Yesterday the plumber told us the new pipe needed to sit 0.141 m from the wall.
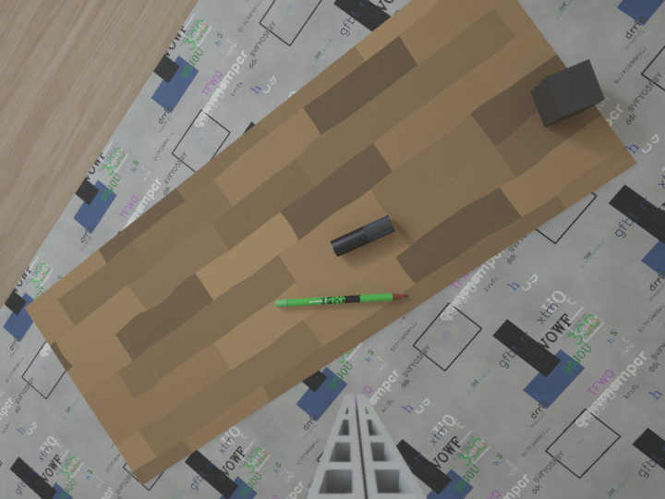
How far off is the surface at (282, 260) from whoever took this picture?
0.427 m.
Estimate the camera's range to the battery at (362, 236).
0.394 m.
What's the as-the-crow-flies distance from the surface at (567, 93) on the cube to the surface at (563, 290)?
0.184 m.
